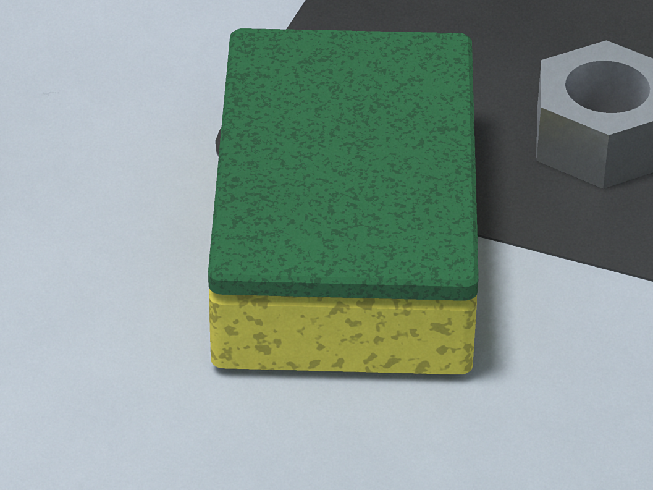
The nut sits 23.3 inches from the camera.
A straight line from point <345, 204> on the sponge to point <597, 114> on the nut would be 3.1 inches long.
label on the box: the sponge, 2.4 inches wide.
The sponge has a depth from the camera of 22.9 inches.
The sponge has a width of 2.4 inches.
